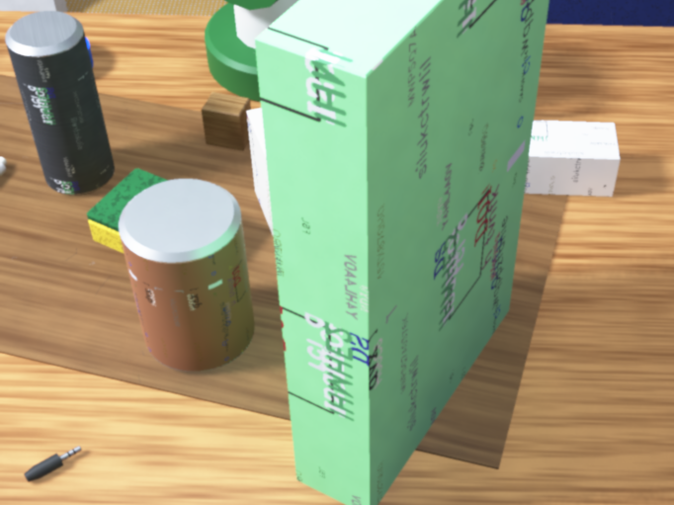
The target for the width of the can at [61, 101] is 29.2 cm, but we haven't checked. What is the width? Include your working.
Depth ≈ 79.1 cm
Opposite edges: (25, 113), (97, 92)
Span in pixels = √((97 - 25)² + (113 - 92)²) = 75 px
Focal length ≈ 1100 px
Actual span = depth × span in pixels / focal length = 79.1 × 75 / 1100 = 5.4 cm
